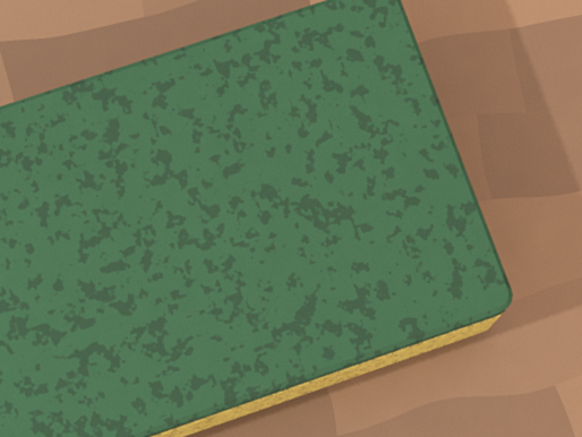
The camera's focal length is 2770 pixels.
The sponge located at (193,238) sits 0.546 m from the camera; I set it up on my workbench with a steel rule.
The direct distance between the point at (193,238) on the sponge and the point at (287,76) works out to 0.038 m.
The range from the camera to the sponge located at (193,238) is 0.546 m.
